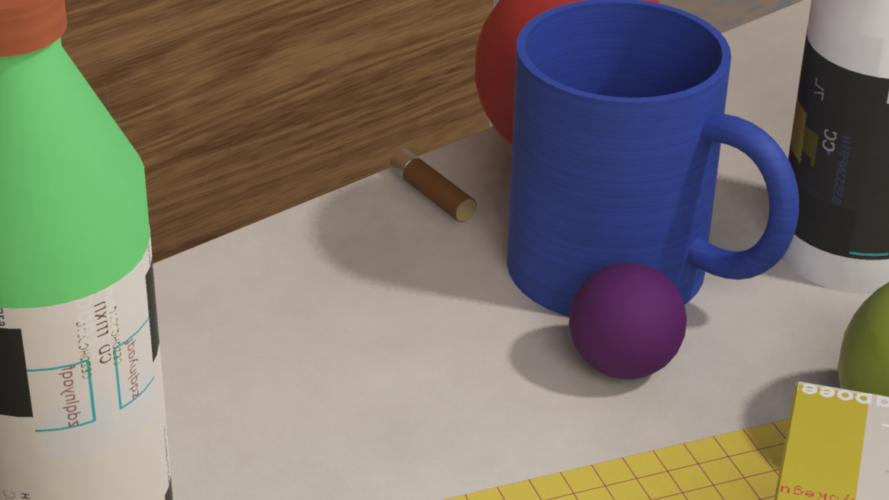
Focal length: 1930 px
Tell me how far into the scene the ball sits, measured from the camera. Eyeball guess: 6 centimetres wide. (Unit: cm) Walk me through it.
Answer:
Physical span ≈ 3.9 cm
Endpoints: (586, 279), (668, 362)
Span in the image = √((668 - 586)² + (362 - 279)²) = 117 px
Depth = focal length · physical span / span in the image = 1930 · 3.9 / 117 = 64.3 cm
